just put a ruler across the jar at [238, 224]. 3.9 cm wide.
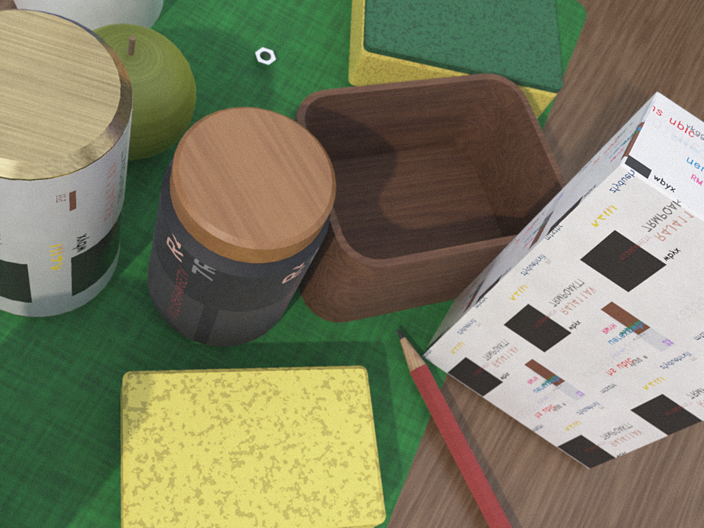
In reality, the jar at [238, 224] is 3.9 cm wide.
